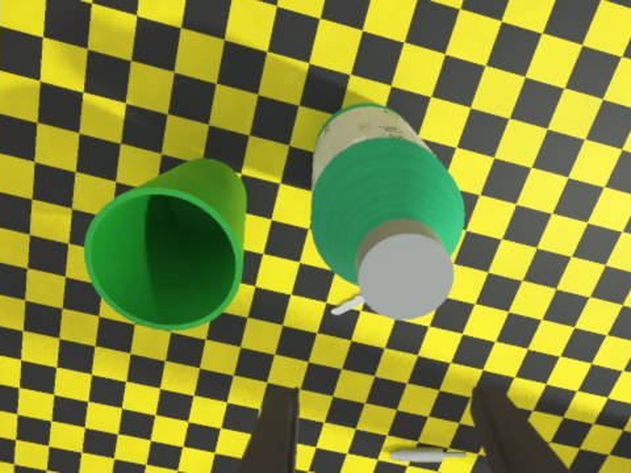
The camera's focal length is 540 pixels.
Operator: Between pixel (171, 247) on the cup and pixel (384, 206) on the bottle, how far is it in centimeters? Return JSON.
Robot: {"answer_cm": 16.6}
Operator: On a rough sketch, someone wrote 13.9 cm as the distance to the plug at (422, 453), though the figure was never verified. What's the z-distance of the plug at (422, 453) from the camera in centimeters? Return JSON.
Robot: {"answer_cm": 39.7}
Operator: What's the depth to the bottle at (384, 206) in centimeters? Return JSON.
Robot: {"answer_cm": 18.4}
